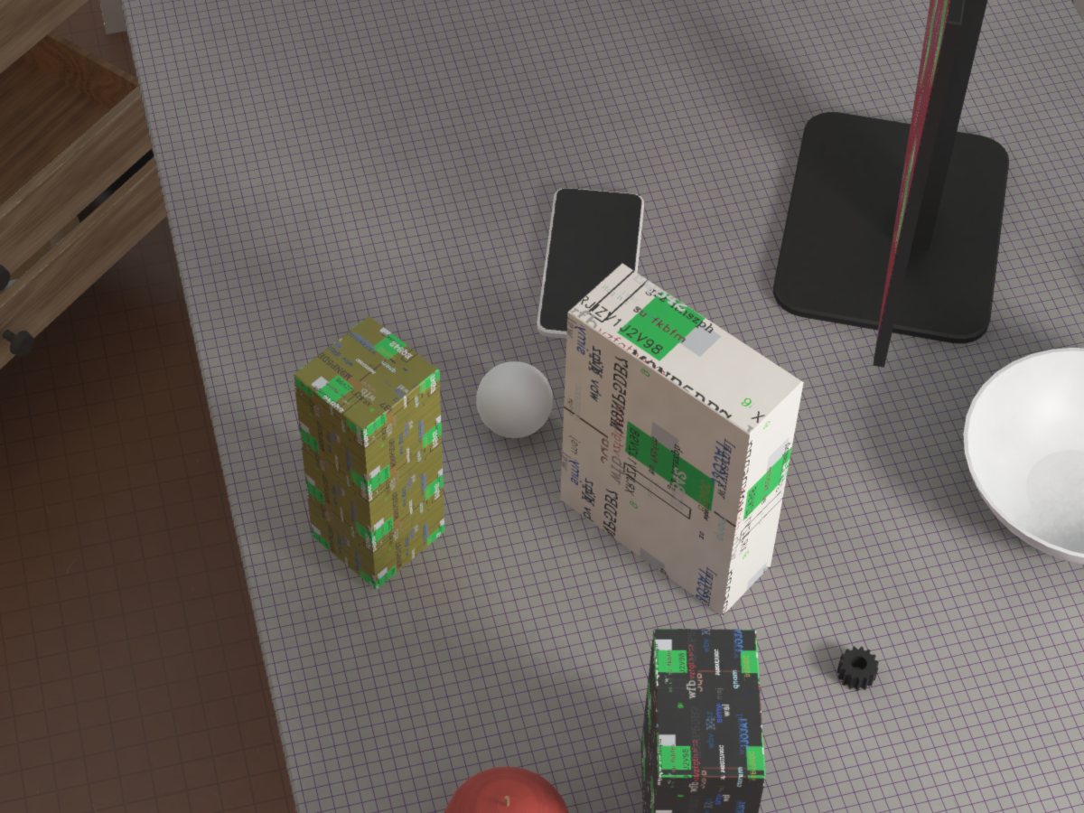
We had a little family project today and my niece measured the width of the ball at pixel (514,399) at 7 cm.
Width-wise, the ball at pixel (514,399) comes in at 7 cm.
